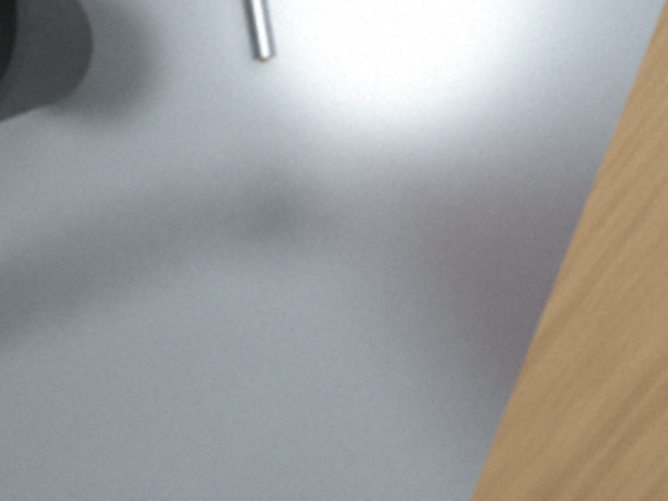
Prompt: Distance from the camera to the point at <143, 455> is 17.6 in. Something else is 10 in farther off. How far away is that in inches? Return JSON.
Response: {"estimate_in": 27.6}

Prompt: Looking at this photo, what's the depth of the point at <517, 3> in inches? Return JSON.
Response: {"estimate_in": 16.1}

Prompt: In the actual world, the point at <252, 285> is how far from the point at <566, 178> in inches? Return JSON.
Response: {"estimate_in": 8.2}

